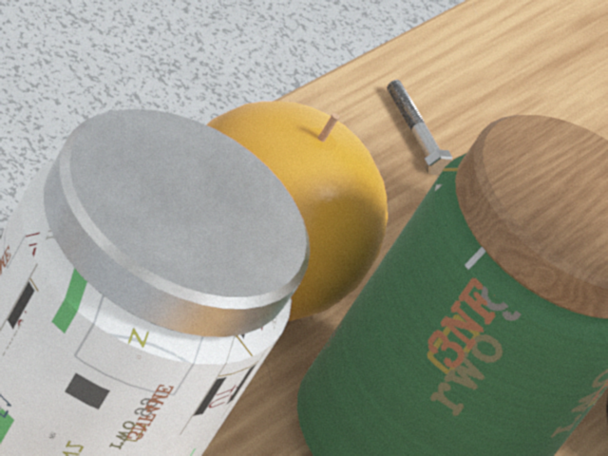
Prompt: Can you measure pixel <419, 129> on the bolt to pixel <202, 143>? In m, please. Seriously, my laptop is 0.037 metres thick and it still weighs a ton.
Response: about 0.259 metres

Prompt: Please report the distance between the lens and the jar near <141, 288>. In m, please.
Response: about 0.659 metres

